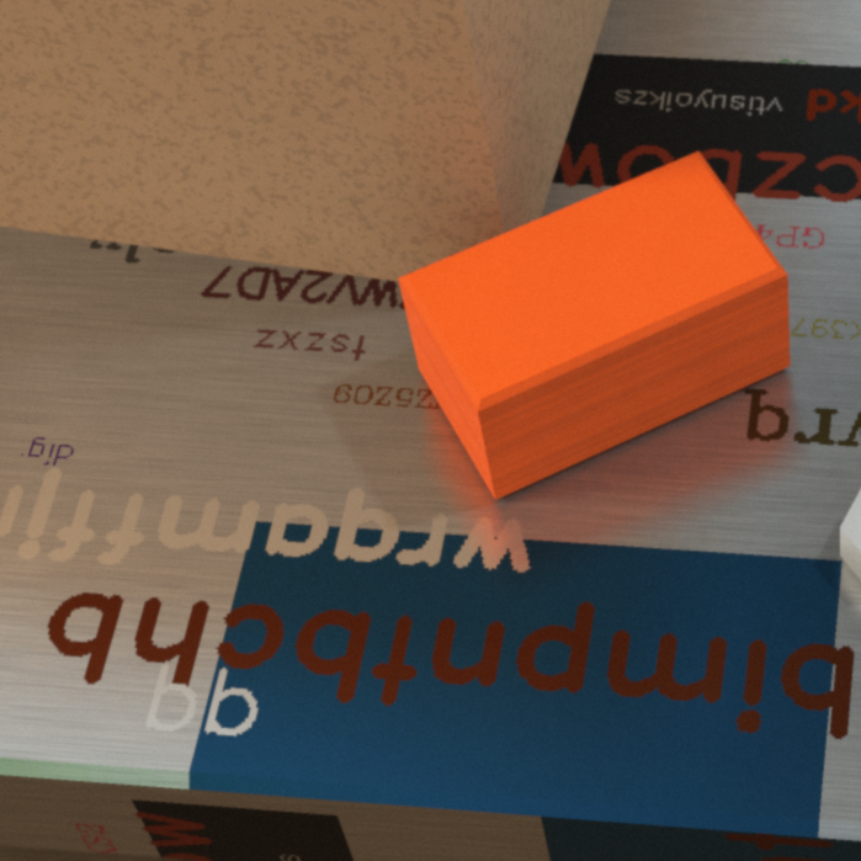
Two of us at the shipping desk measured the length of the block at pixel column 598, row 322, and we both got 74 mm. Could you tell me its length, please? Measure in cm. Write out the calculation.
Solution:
Physical size ≈ 7.4 cm, as given
No estimate is needed, so the answer is 7.4 cm.
